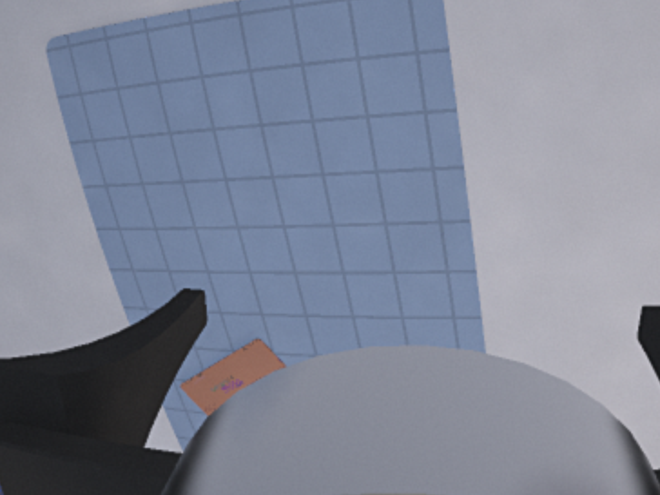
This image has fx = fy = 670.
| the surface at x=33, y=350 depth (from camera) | 0.489 m |
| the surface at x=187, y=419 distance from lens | 0.459 m |
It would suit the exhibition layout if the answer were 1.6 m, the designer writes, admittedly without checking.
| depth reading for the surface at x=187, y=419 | 0.459 m |
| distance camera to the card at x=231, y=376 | 0.42 m |
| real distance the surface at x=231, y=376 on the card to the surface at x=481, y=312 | 0.168 m |
